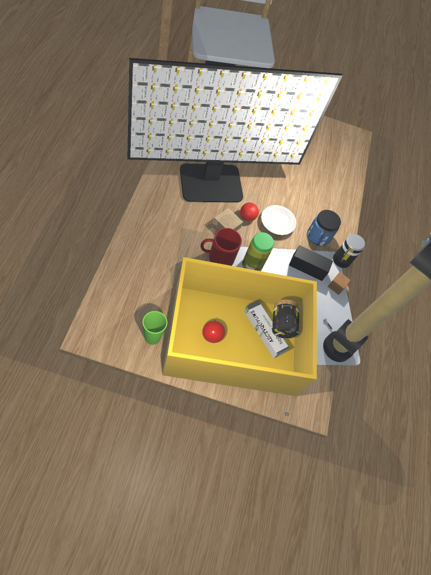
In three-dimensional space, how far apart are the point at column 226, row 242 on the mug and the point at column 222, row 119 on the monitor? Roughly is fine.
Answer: 0.4 metres
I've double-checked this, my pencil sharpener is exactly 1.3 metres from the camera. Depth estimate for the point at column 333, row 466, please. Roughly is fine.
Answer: 2 metres
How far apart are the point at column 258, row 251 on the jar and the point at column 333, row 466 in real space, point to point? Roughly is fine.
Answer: 1.1 metres
